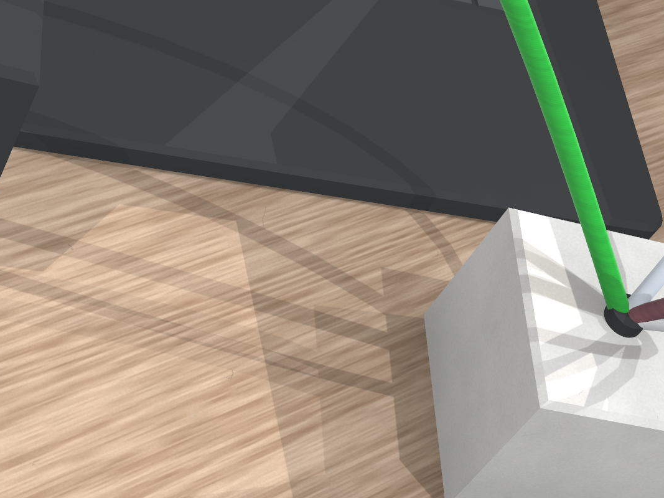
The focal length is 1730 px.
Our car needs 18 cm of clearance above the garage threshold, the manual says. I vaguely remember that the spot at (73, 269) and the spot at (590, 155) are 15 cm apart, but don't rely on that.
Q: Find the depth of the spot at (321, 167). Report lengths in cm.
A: 59.8
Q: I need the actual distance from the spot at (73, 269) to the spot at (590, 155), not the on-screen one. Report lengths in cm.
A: 21.9
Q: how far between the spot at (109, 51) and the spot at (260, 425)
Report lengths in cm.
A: 14.3
